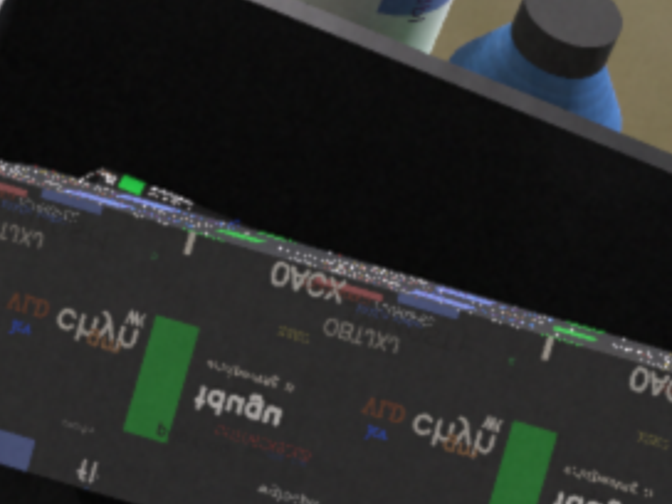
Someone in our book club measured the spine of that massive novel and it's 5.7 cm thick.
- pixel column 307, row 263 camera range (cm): 105.1
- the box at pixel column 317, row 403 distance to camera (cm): 103.3
